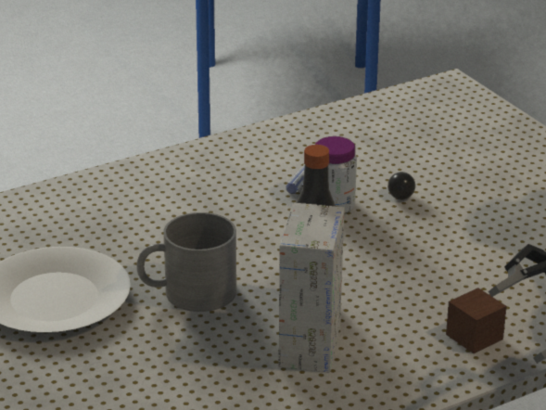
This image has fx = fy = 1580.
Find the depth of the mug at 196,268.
Approx. 1.97 m
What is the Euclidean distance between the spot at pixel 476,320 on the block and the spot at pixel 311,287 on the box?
Approx. 0.22 m
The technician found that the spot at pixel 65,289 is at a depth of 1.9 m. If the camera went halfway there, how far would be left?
0.95 m
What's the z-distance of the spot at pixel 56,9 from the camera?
Approx. 3.98 m
